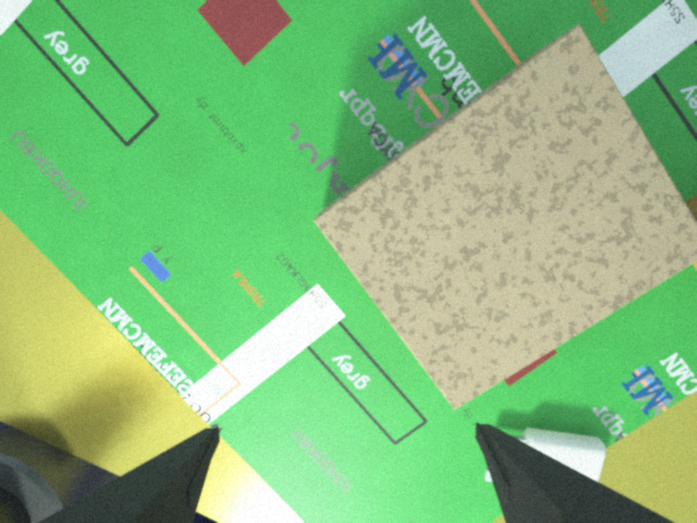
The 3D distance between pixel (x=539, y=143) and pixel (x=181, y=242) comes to 181 mm.
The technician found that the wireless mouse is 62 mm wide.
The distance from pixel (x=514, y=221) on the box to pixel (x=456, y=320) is 49 mm.
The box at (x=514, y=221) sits 191 mm from the camera.
